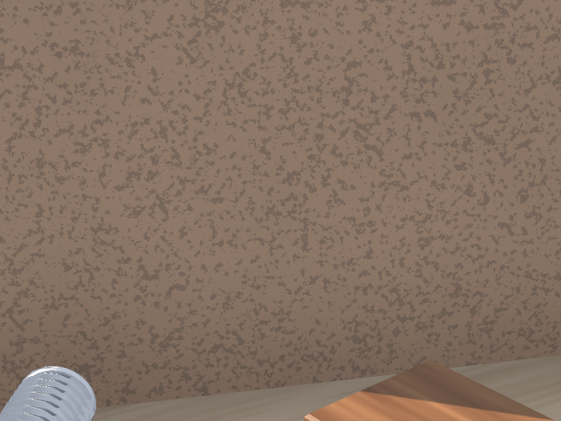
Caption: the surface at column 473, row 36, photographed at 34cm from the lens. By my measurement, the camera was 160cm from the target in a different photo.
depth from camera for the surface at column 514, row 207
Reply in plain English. The range from the camera to the surface at column 514, row 207 is 36cm.
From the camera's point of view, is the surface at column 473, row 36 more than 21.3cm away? yes
